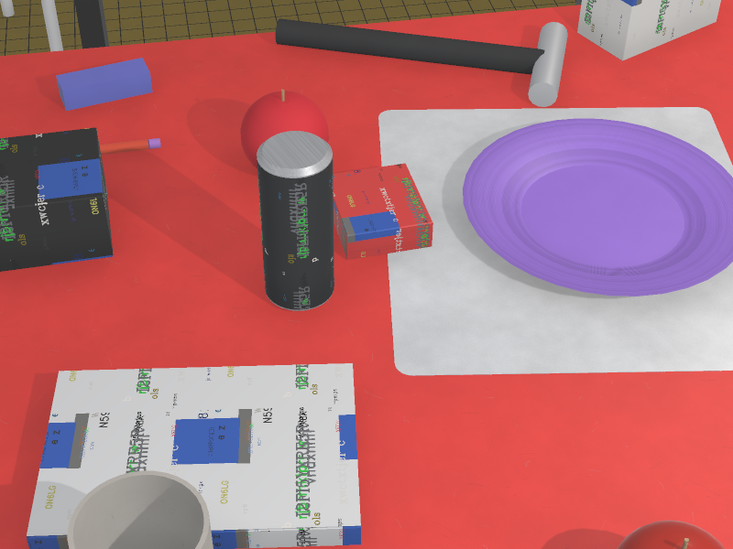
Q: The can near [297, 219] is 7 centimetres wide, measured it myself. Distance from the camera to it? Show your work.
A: True size ≈ 7.0 cm (given)
Edge pixels: (261, 222), (333, 219)
Apparent size = √((333 − 261)² + (222 − 219)²) = 72 px
Focal length ≈ 1220 px
Distance = focal length × true size / apparent size = 1220 × 7.0 / 72 = 118.6 cm
